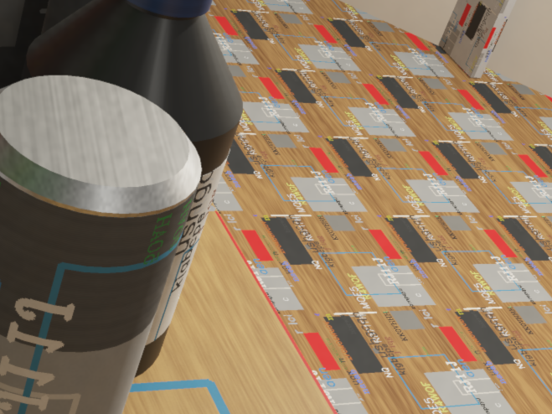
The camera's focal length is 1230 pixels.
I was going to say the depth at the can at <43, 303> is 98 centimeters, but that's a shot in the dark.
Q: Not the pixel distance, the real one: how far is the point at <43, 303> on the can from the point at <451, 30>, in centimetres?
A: 276.7
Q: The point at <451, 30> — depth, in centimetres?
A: 296.1
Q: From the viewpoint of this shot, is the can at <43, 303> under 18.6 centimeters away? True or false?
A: False
